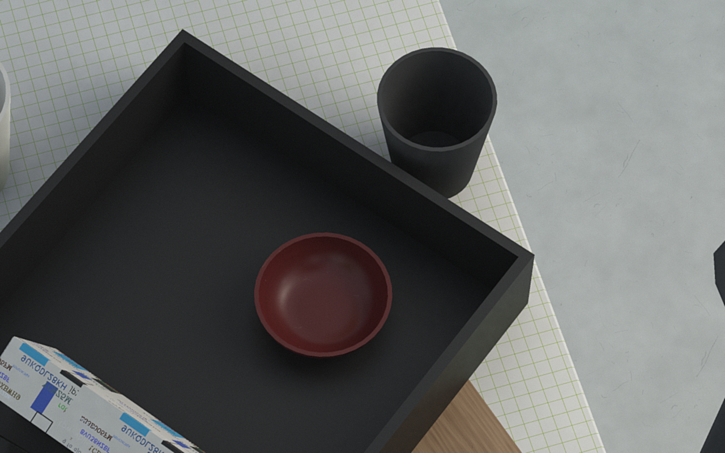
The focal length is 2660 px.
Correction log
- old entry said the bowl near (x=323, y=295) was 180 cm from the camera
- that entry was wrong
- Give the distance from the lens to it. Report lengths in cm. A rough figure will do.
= 185
